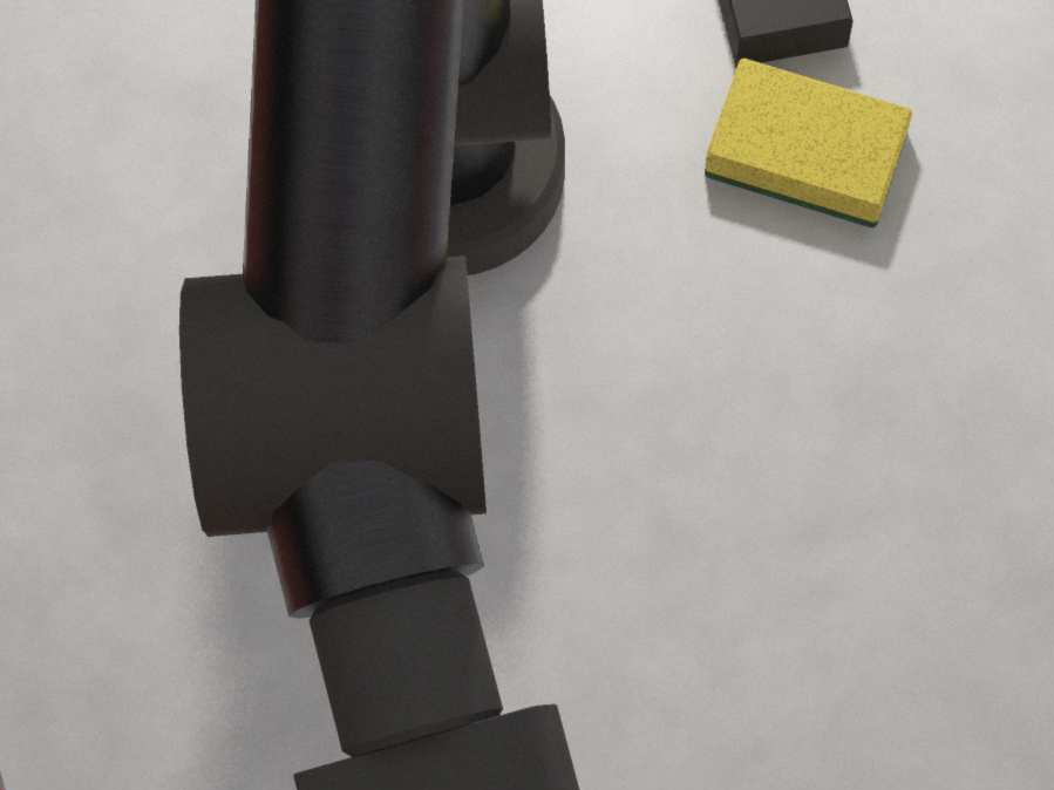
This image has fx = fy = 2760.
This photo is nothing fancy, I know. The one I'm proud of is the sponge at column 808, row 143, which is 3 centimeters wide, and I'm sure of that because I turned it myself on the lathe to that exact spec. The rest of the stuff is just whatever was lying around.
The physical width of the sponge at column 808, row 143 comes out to 3 centimeters.
